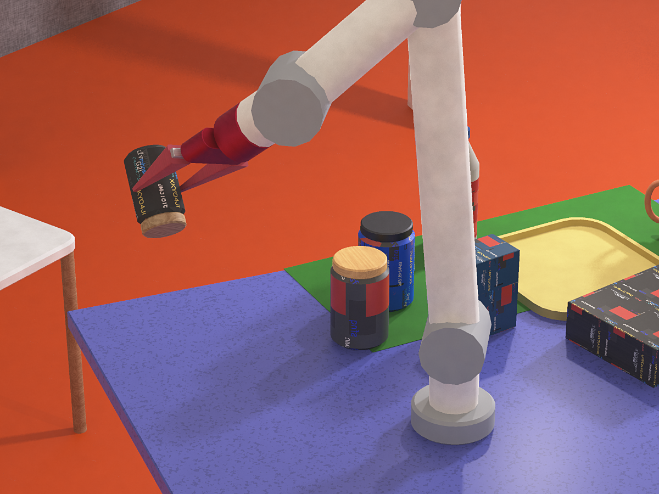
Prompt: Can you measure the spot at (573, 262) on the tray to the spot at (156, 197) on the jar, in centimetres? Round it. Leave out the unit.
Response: 79

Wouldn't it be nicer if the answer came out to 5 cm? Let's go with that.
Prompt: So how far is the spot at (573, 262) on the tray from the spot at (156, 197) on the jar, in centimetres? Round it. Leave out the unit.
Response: 79

